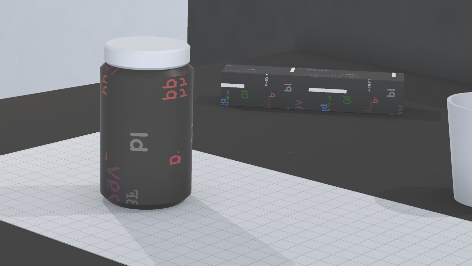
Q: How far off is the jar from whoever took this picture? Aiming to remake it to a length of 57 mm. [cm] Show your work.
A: Real size ≈ 14.0 cm
Opposite edges: (146, 36), (146, 209)
Size in the image = 209 - 36 = 173 px
Focal length ≈ 1190 px
Distance from the camera = focal length × real size / size in the image = 1190 × 14.0 / 173 = 96.3 cm
